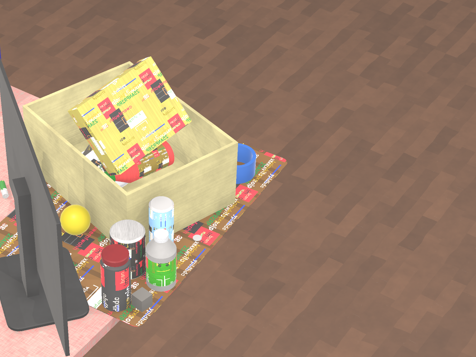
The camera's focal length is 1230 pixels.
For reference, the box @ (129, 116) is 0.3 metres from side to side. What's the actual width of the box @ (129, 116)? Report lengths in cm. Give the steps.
Real size: about 30.0 cm (as stated)
Answer: 30.0 cm
